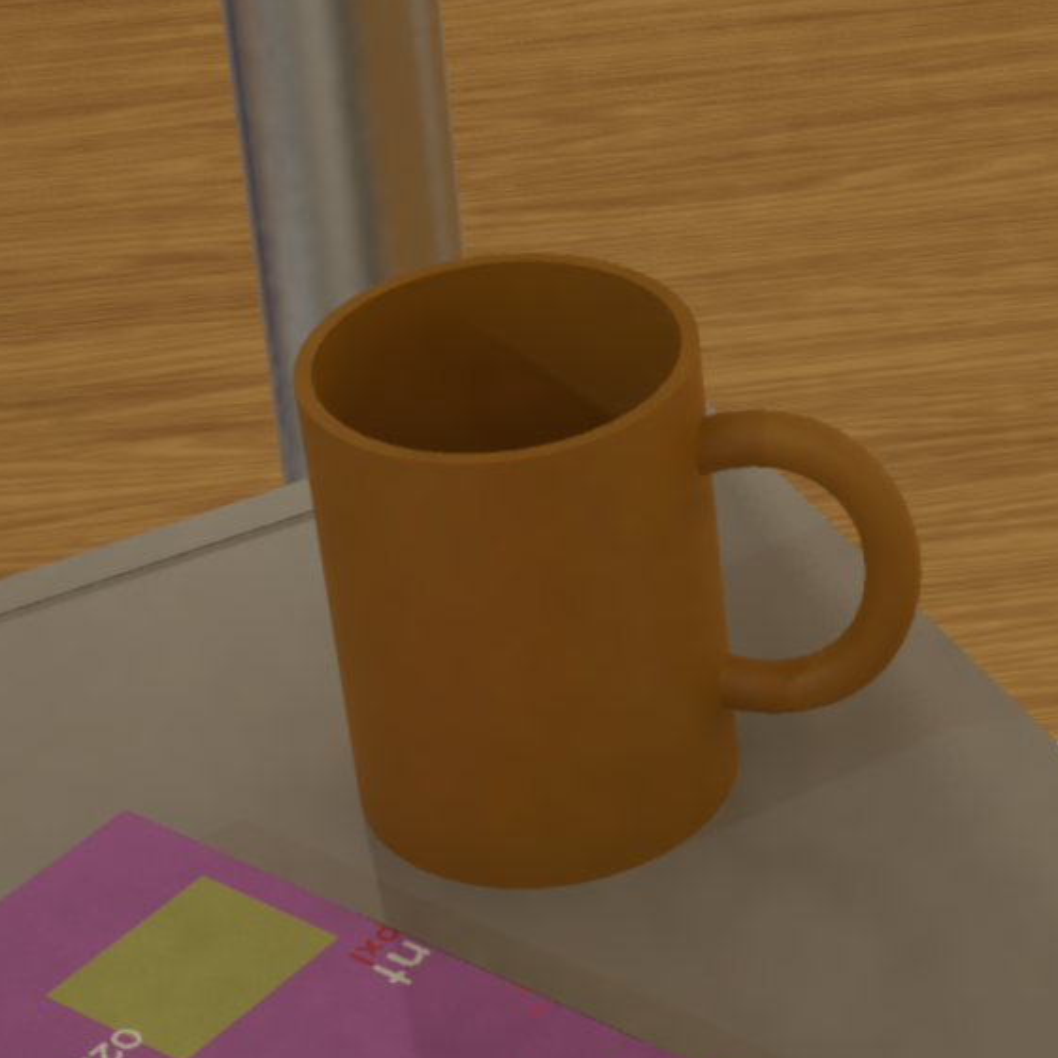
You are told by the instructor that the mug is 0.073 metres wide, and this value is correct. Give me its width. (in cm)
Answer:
7.3
